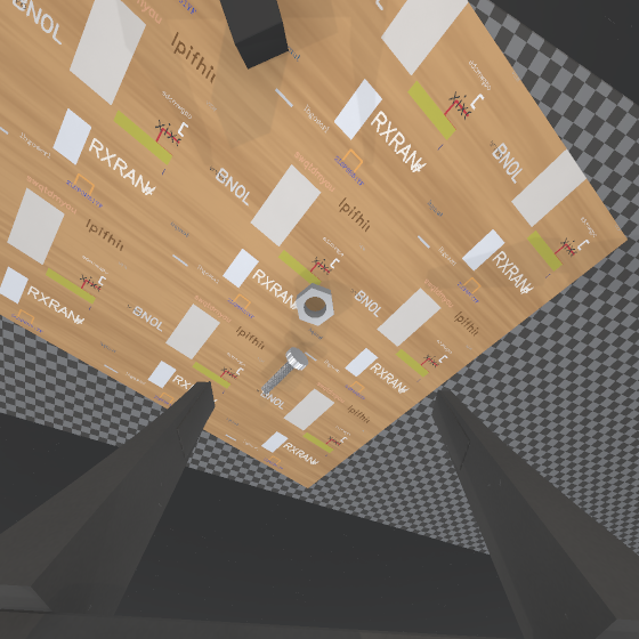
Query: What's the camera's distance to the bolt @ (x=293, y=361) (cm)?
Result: roughly 24.8 cm
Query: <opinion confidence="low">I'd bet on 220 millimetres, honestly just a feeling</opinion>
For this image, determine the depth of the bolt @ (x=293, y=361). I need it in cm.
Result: roughly 24.8 cm
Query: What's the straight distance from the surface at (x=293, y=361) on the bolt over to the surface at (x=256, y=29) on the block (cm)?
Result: roughly 23.1 cm
